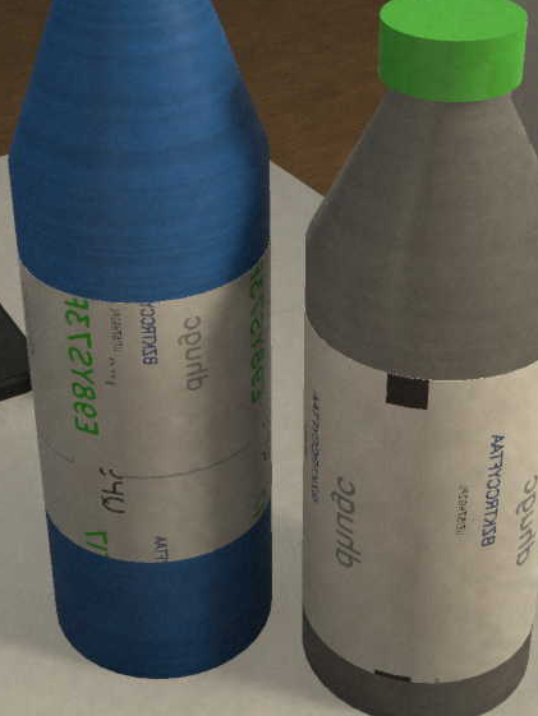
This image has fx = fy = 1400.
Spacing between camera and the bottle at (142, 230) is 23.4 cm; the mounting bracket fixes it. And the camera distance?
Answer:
23.4 cm
